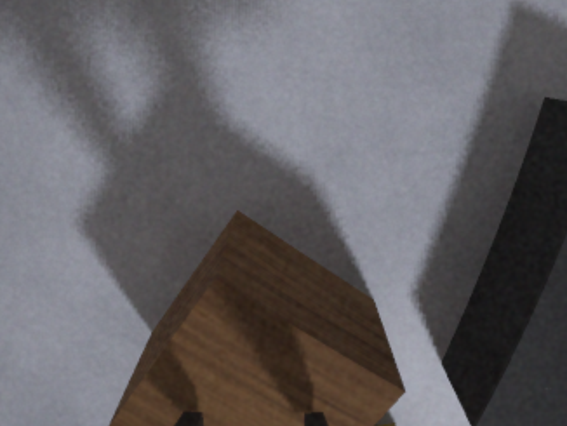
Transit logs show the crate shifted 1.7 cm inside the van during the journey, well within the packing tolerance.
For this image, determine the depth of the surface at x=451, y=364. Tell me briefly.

Approximately 19.3 cm.

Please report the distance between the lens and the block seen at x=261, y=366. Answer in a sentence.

I'd say 13.7 cm.

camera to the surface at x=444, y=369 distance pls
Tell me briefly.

About 19.8 cm from the camera.

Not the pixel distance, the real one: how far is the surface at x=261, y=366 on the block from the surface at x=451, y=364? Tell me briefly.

9 cm or so.

